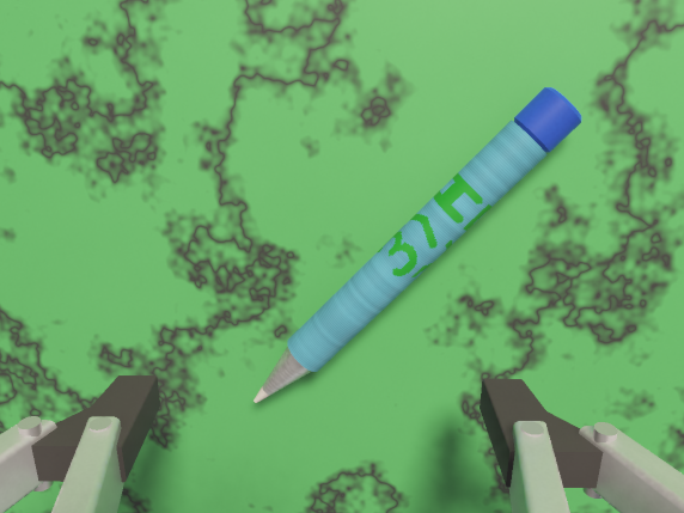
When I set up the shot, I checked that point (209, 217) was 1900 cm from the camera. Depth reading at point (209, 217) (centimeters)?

It looks closer to 18.2 cm, so I'd double-check that 1900 cm.

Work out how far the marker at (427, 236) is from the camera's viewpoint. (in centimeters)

Depth: 16.6 cm.

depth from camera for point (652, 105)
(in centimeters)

It's 16.4 cm away.

